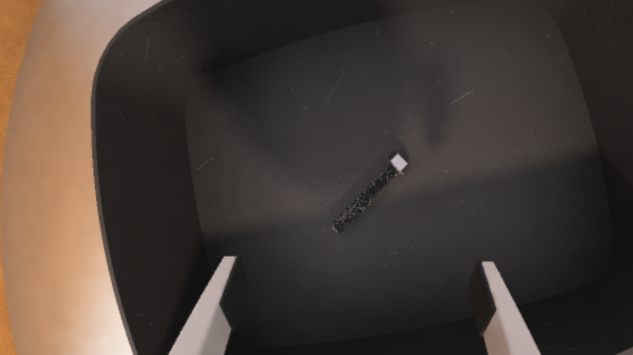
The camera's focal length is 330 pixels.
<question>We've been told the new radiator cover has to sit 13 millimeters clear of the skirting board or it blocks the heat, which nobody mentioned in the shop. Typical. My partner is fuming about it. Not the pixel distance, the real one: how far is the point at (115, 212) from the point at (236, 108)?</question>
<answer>102 millimeters.</answer>
